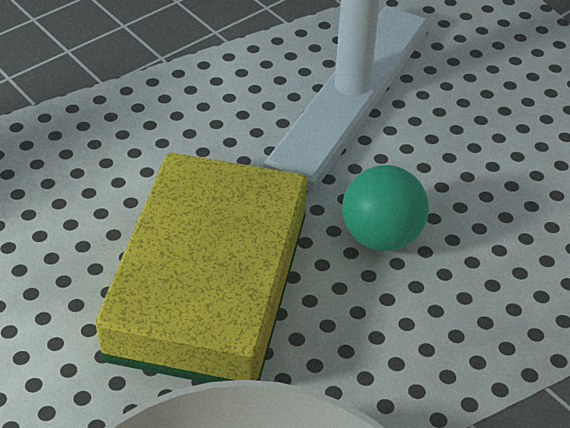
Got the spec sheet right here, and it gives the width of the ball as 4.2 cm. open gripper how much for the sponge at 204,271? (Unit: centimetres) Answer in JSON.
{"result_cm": 7.7}
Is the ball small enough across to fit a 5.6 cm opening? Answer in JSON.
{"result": true}
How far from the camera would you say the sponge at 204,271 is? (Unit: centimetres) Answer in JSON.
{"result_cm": 48.7}
